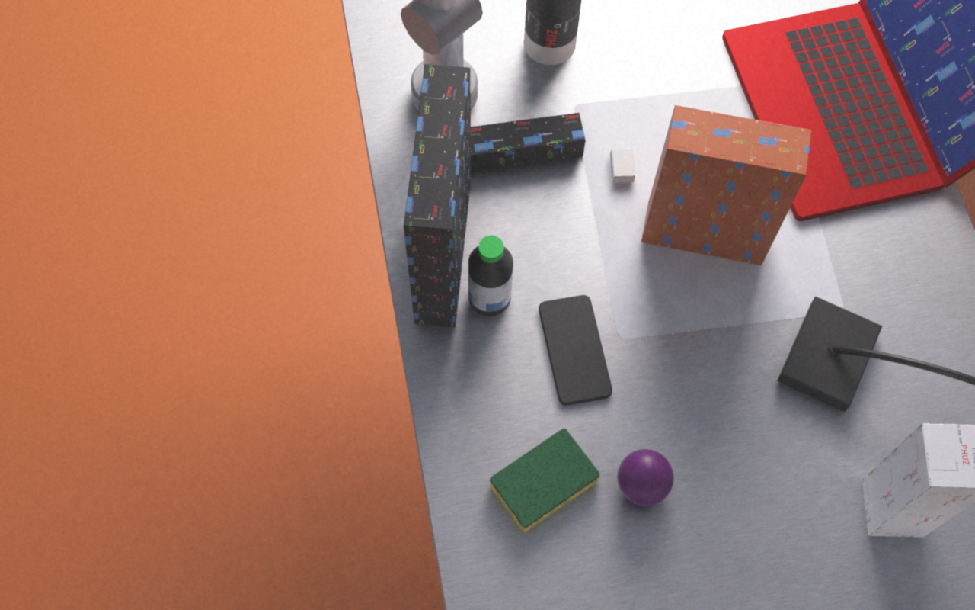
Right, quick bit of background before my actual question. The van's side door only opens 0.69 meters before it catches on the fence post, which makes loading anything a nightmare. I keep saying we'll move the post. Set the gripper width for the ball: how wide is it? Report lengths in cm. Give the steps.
Depth: about 140.3 cm
Edges: (625, 457), (665, 497)
Span in pixels = sqrt((665 - 625)^2 + (497 - 457)^2) = 57 px
Focal length: about 1200 px
Physical span = depth * span in pixels / focal length = 140.3 * 57 / 1200 = 6.7 cm
